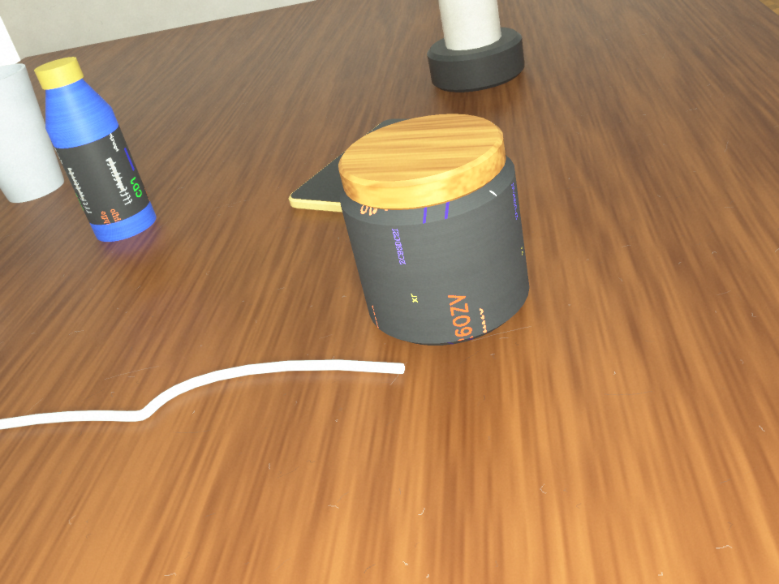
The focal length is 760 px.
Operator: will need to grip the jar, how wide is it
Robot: About 85 millimeters
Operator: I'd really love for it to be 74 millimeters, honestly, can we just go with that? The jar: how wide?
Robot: About 85 millimeters
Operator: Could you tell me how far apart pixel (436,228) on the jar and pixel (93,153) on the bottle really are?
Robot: About 321 millimeters
